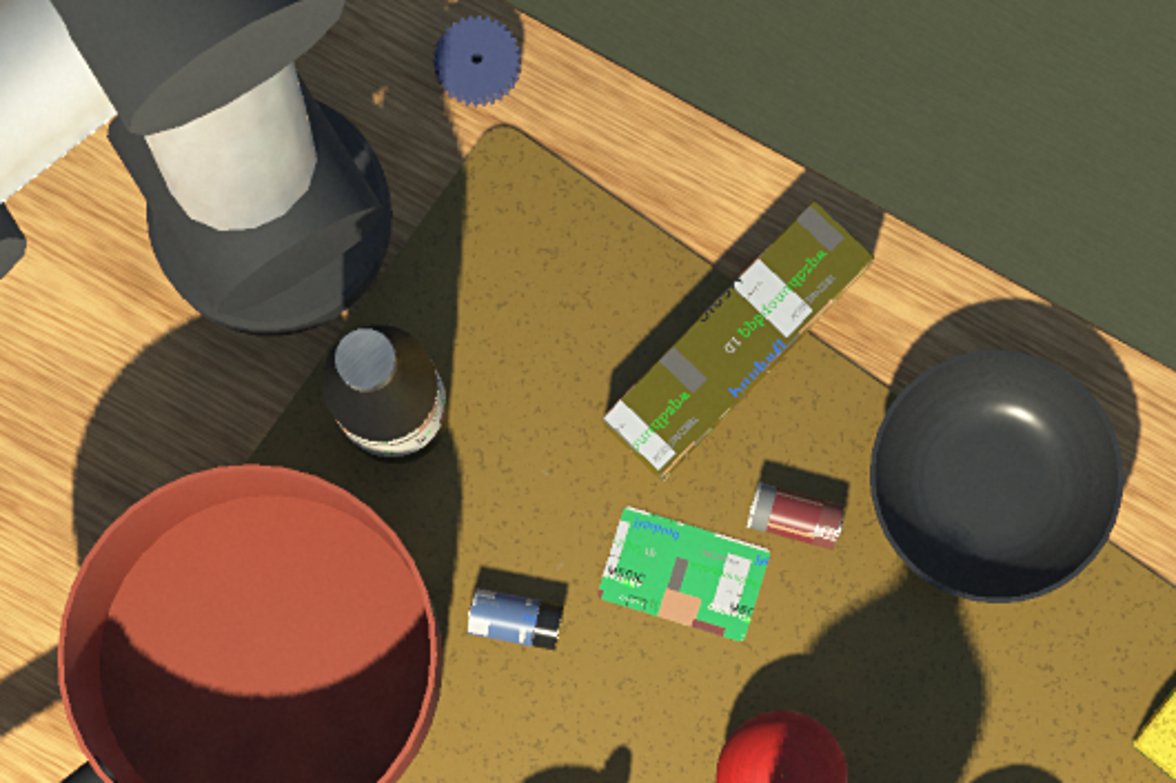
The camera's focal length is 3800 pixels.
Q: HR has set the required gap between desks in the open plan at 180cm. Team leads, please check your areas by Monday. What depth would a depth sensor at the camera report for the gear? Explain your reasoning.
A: Physical size ≈ 4.9 cm
Edges: (433, 60), (520, 60)
Size in pixels = 520 - 433 = 87 px
Depth = focal length * physical size / size in pixels = 3800 * 4.9 / 87 = 214.0 cm
